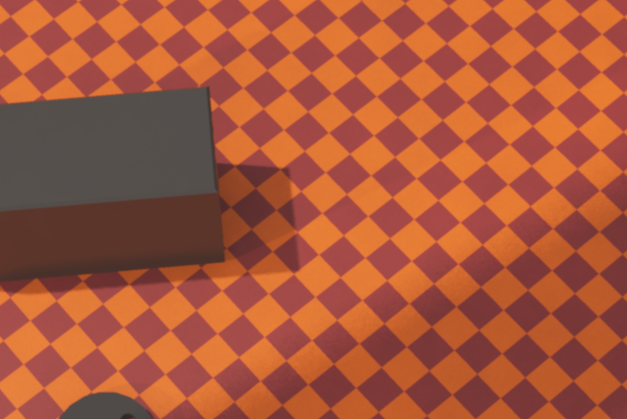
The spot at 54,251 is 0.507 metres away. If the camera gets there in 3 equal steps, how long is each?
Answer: Going by the figure you gave, it's 0.169 metres.
